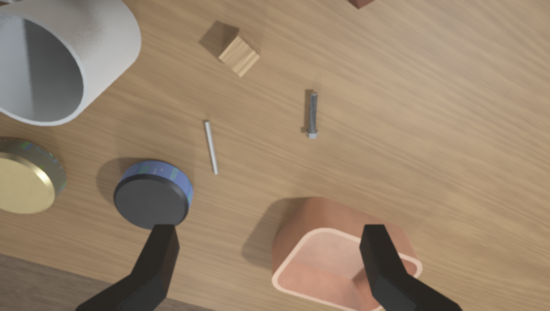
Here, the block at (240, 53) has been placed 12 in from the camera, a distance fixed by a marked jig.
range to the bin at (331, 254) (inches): 19.4
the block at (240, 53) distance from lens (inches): 12
